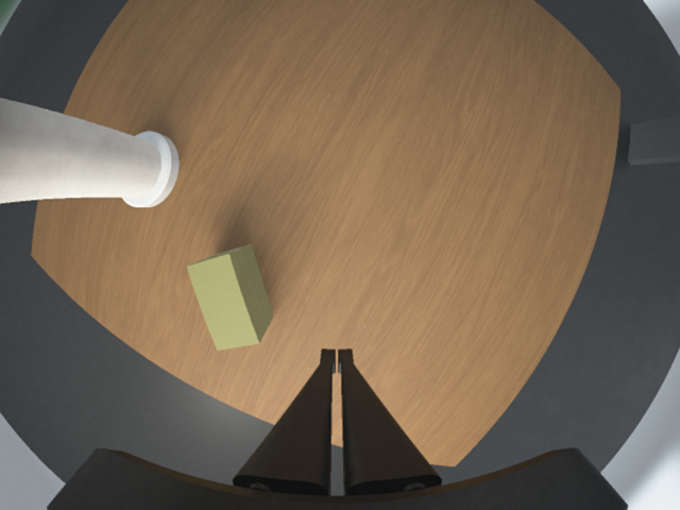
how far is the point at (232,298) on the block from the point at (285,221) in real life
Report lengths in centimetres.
9.9 cm

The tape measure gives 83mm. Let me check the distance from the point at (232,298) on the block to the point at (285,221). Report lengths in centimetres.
8.3 cm

